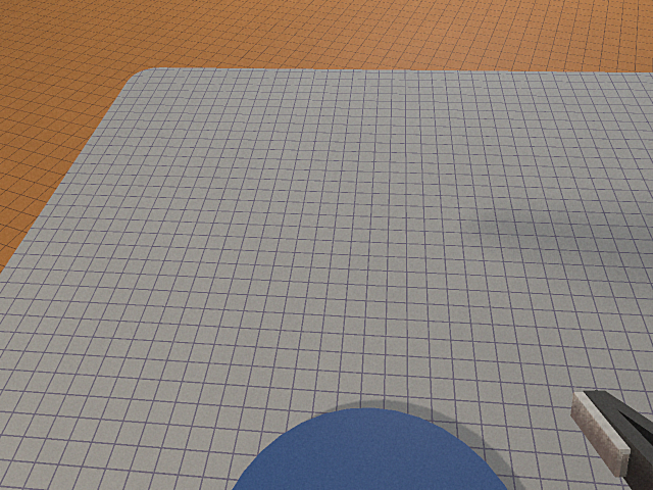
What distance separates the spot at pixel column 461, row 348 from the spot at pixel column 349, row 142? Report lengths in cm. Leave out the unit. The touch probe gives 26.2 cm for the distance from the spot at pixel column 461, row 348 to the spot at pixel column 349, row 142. 26.2
